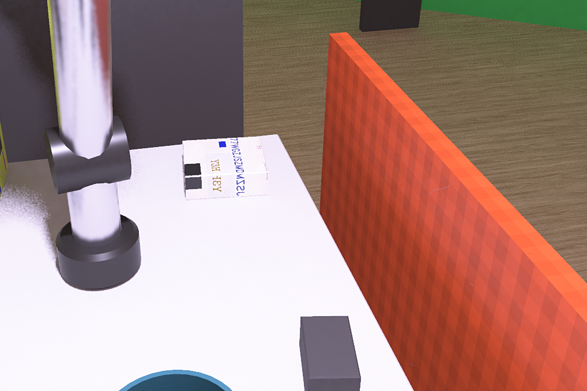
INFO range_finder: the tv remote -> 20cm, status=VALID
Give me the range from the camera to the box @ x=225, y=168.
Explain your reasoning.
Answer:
Real size: about 8.1 cm
Opposite edges: (184, 170), (266, 165)
Apparent size = sqrt((266 - 184)^2 + (170 - 165)^2) = 82 px
Focal length: about 720 px
Depth = focal length * real size / apparent size = 720 * 8.1 / 82 = 71.1 cm
